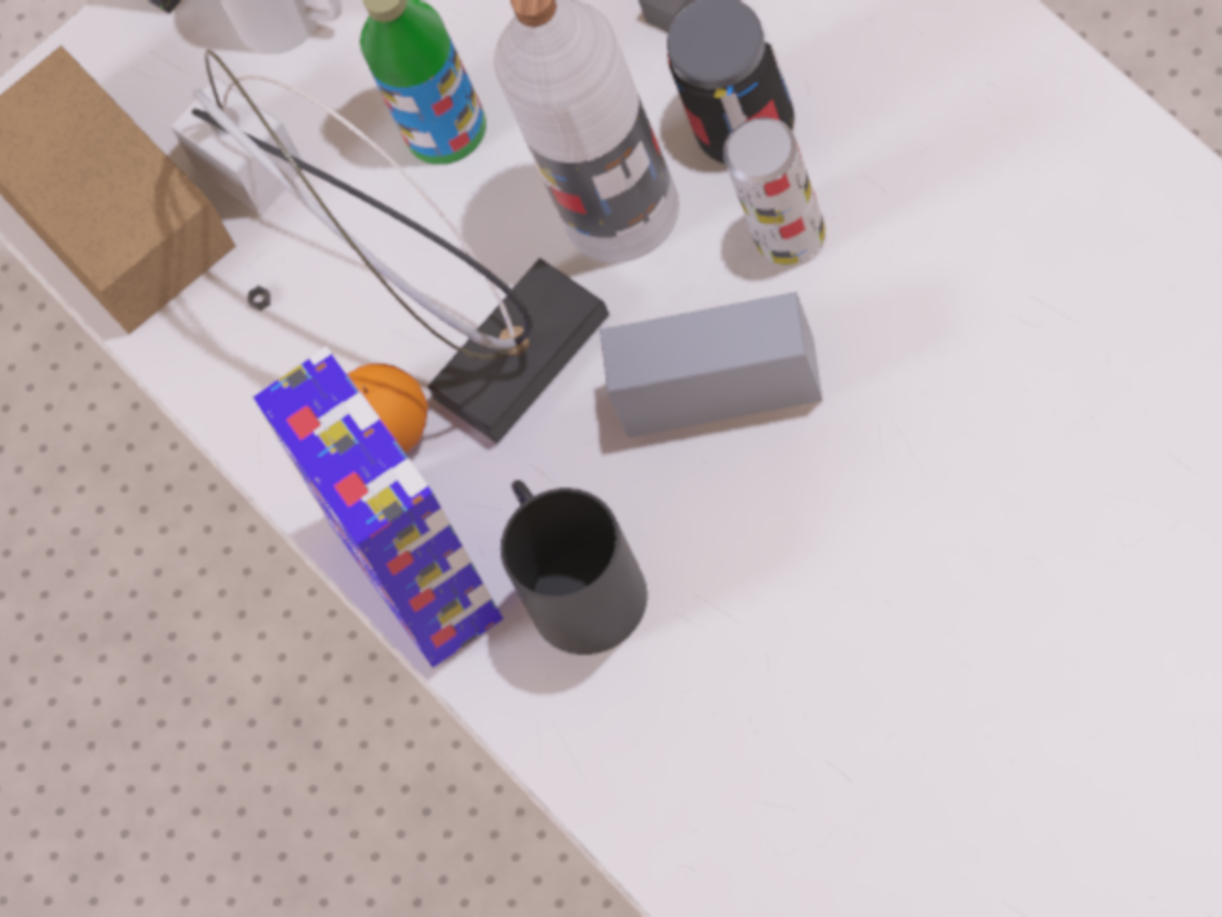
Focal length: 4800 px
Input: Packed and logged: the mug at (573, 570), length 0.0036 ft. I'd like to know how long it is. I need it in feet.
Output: About 0.4 ft, going by the photo. Is 0.0036 ft a typo?
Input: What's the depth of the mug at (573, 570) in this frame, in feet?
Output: Roughly 11.3 ft.
